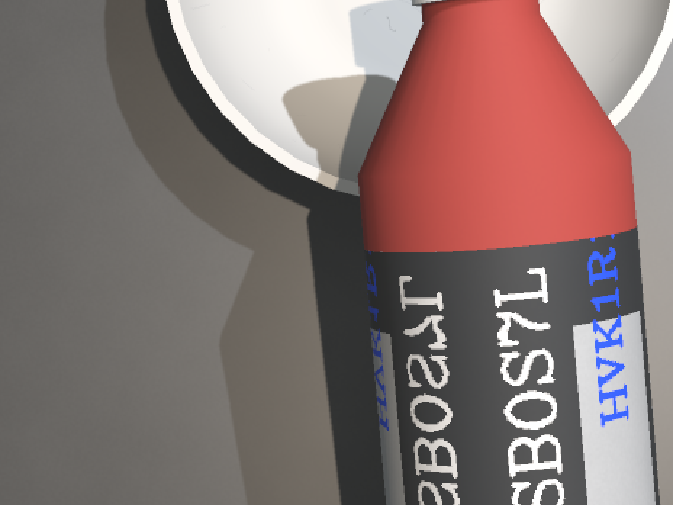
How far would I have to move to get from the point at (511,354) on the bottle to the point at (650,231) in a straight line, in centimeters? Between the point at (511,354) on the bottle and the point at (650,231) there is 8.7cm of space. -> 8.7 centimetres
